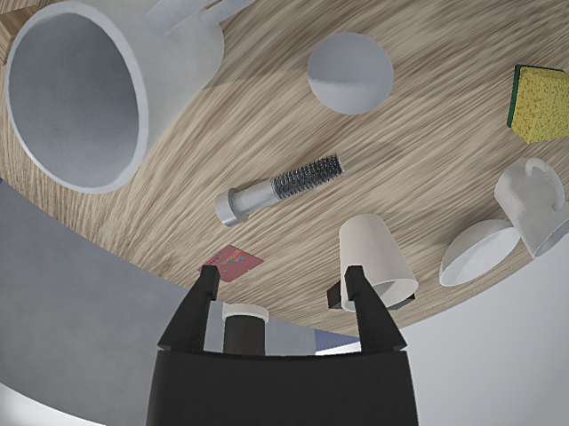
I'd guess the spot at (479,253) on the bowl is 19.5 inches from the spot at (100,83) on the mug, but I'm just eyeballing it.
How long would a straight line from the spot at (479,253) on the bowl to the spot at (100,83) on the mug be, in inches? approx. 19.3 inches
